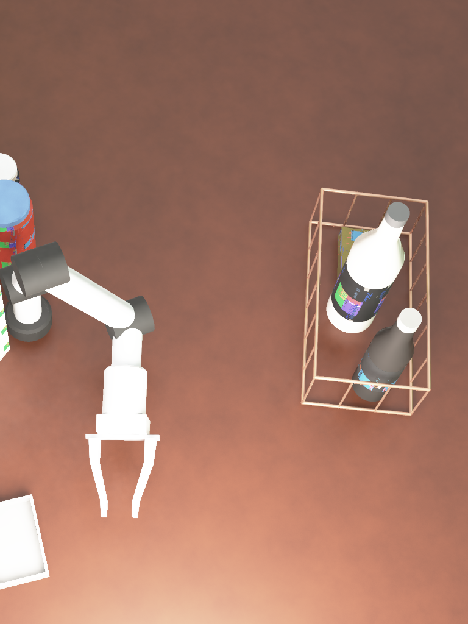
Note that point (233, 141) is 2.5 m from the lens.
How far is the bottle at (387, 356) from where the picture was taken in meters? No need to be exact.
2.1 m from the camera.

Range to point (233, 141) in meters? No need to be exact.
Depth: 2.5 m.

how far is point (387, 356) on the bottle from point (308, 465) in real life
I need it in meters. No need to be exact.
Straight line: 0.3 m.

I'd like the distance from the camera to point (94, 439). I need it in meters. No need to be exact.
The depth is 2 m.

